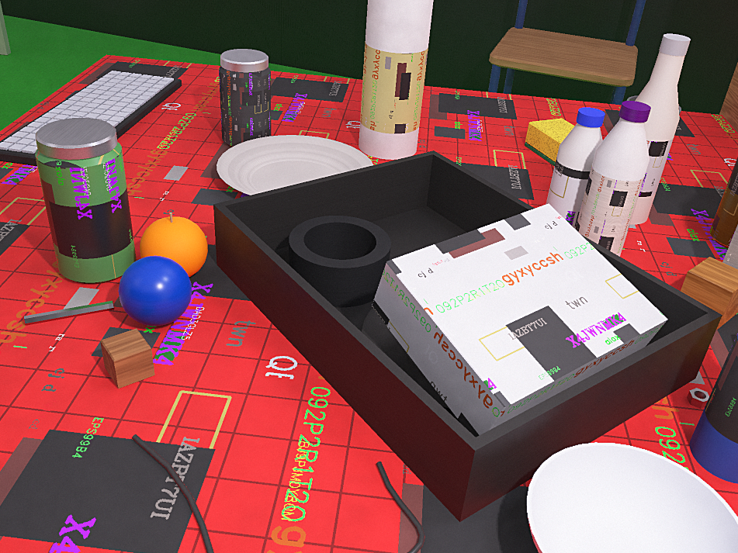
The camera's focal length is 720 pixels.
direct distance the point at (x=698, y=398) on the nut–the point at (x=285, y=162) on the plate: 61.2 cm
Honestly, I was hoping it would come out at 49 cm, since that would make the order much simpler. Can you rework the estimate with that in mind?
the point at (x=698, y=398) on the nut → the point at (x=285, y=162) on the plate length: 61.2 cm
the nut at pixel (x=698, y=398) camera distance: 64.4 cm
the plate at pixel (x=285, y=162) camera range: 100.9 cm
